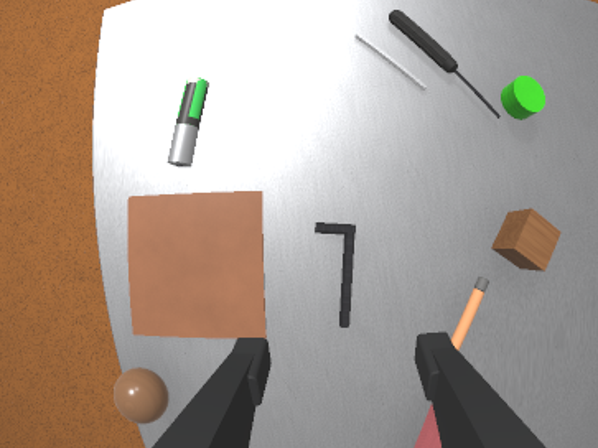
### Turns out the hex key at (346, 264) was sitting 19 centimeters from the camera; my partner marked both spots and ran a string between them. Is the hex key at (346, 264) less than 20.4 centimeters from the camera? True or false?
True

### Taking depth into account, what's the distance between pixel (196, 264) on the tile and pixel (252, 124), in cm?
8.6 centimeters

